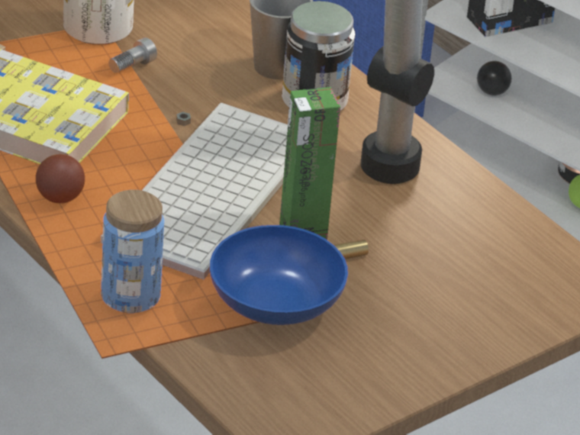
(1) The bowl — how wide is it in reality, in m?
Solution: Roughly 0.15 meters.
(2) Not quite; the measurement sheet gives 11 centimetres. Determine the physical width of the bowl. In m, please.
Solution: 0.11 meters
